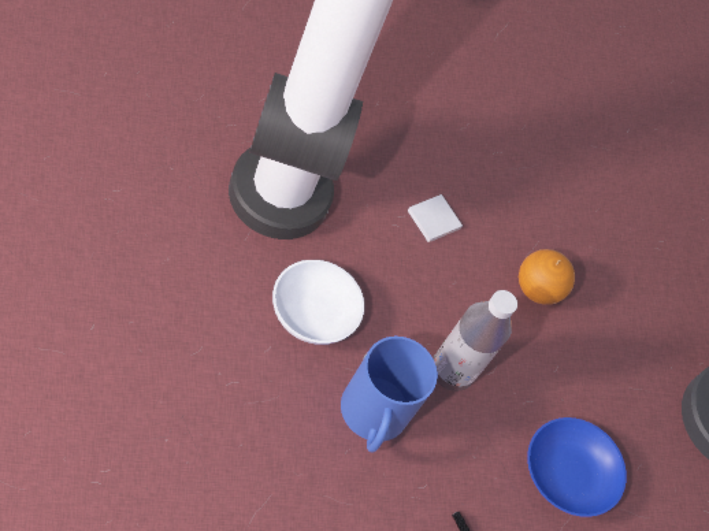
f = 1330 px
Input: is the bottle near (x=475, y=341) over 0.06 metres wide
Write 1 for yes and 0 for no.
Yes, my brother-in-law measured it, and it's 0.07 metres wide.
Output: 1.
